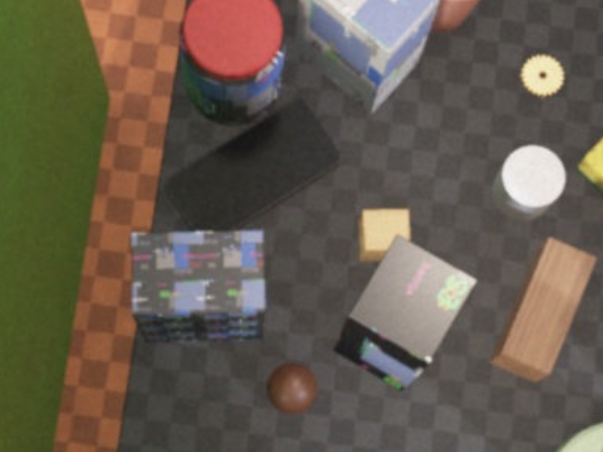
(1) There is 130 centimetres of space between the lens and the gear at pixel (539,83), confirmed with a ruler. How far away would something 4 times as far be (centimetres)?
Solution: It works out to 520cm.
